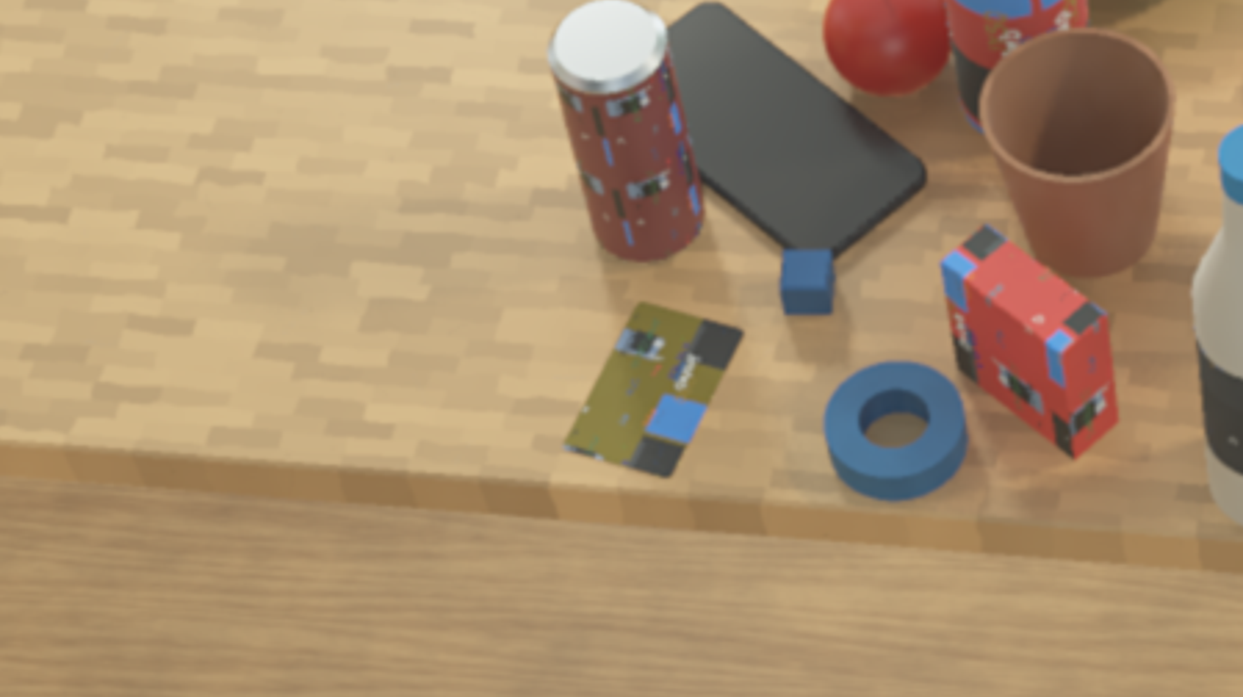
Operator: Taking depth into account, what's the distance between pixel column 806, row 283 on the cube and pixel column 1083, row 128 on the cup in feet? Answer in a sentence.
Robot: As the crow flies, pixel column 806, row 283 on the cube to pixel column 1083, row 128 on the cup is 0.5 feet.
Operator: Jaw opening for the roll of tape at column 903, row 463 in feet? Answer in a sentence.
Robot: The span of the roll of tape at column 903, row 463 from edge to edge is 0.2 feet.
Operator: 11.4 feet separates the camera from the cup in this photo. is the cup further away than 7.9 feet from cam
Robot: yes
